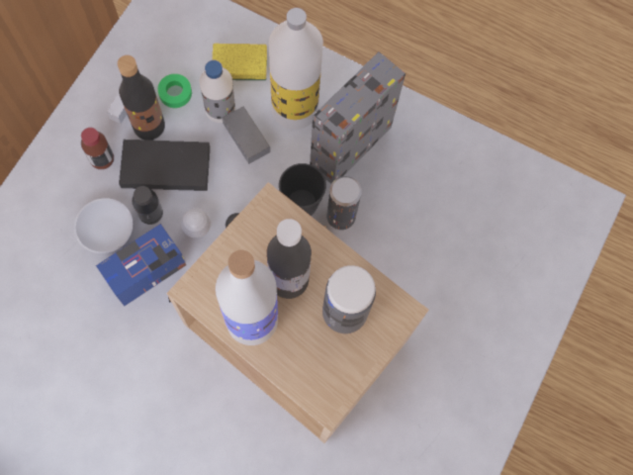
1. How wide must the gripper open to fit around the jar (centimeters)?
6 cm
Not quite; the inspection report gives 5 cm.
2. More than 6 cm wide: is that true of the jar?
No
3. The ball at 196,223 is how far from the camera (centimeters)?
115 cm
